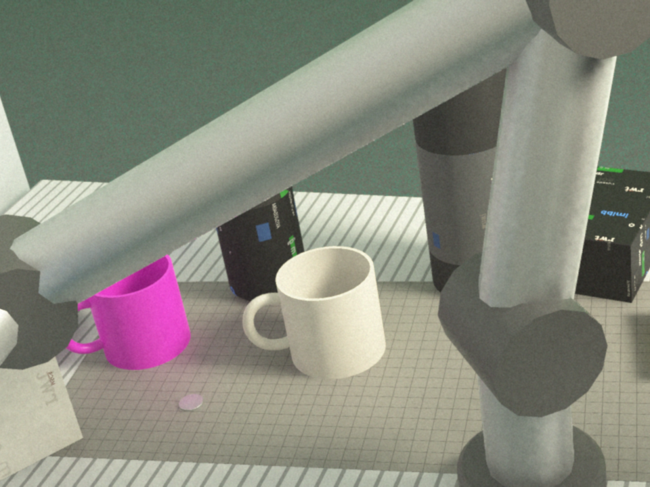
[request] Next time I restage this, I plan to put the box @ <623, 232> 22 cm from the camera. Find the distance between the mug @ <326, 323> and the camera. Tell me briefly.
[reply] Roughly 97 cm.
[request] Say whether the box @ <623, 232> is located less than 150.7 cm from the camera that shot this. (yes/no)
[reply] Yes.
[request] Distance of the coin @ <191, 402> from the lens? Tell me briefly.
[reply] Roughly 100 cm.
